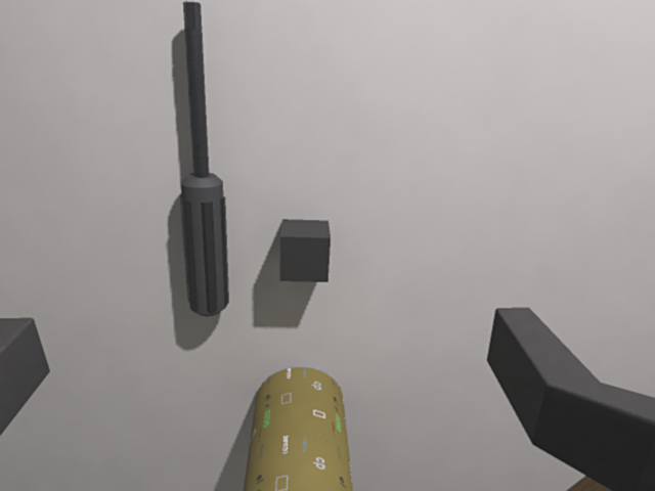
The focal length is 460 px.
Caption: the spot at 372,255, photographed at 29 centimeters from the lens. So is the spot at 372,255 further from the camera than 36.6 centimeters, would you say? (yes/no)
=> no
